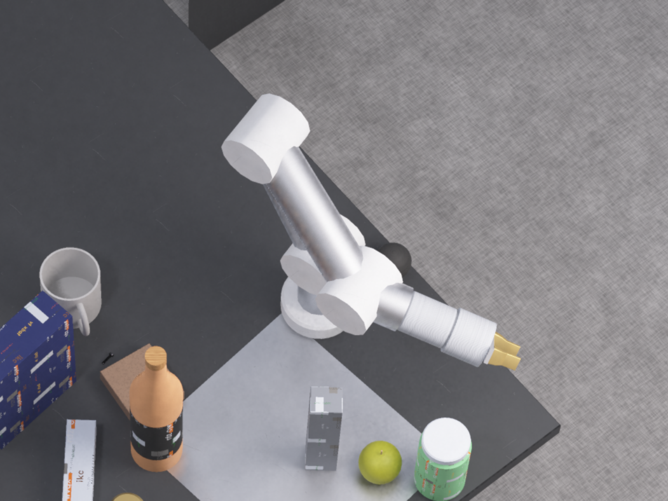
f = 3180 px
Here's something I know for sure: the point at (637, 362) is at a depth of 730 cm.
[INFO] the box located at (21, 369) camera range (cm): 594
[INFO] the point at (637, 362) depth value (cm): 730
